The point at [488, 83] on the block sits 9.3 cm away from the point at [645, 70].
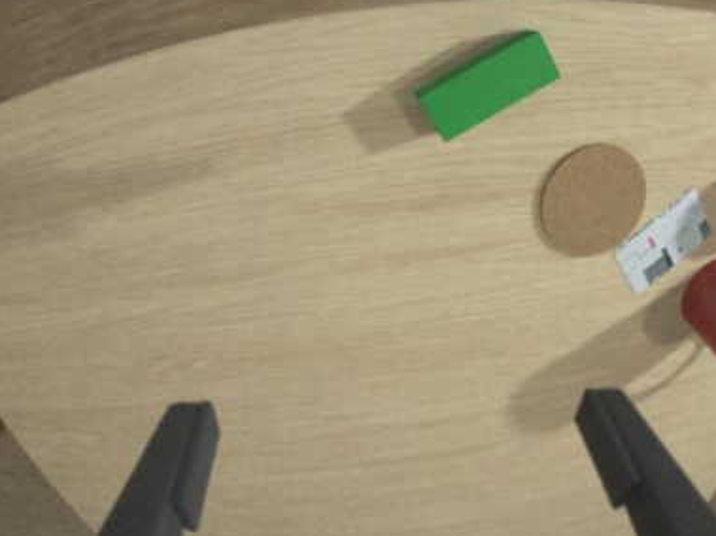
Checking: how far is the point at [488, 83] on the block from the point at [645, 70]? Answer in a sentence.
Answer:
I get 9.3 cm.
